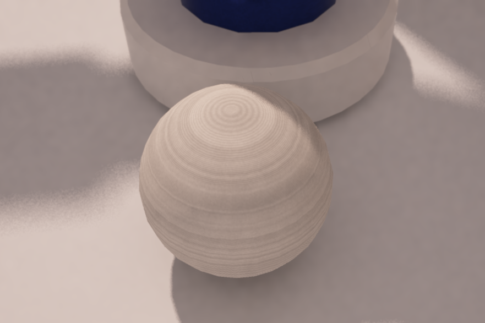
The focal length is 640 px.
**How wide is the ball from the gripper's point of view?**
2.5 inches

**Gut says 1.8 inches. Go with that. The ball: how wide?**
2.5 inches

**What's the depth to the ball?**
7.4 inches

